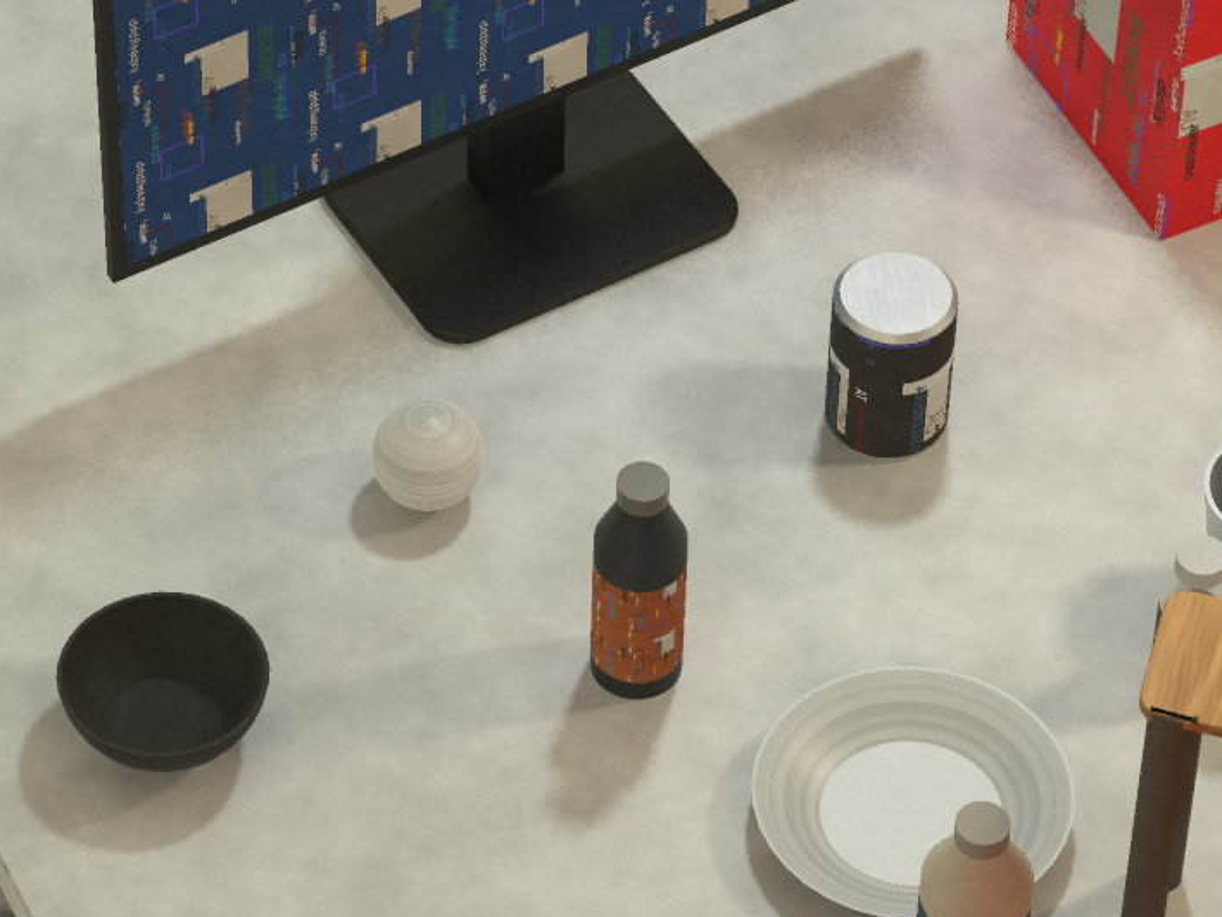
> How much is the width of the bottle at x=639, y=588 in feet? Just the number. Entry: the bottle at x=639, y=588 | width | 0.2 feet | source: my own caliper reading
0.2
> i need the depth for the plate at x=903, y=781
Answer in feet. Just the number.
13.5
